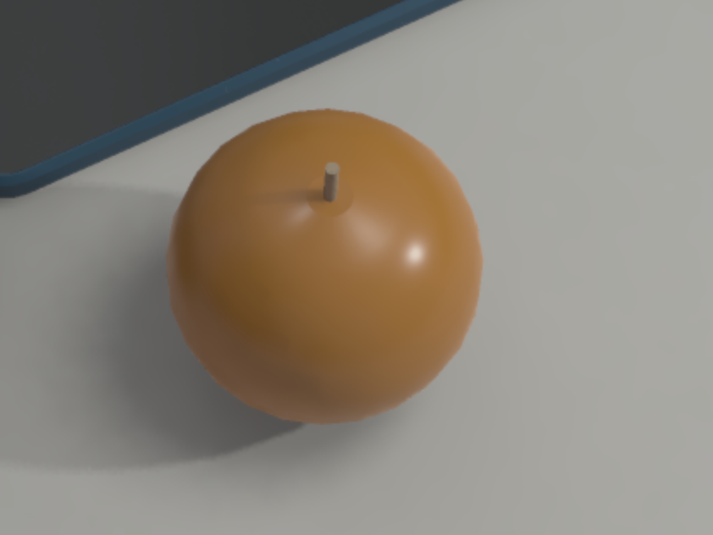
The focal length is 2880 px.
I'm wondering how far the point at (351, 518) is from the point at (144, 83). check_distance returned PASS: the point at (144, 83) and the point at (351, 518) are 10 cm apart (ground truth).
10 cm
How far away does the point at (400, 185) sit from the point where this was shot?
52.2 cm
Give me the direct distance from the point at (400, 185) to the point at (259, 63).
7.3 cm
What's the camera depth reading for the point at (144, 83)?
58 cm
